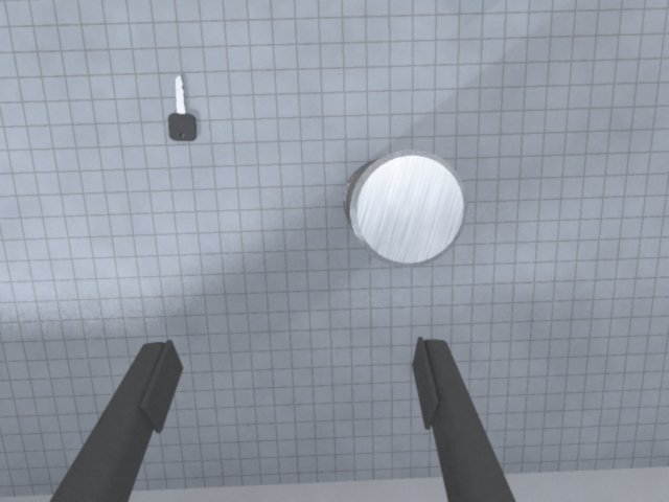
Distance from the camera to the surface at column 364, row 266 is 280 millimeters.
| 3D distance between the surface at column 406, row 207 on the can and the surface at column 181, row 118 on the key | 169 millimeters |
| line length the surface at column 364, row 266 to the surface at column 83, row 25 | 245 millimeters |
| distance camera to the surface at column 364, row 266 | 280 millimeters |
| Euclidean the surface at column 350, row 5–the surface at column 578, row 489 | 394 millimeters |
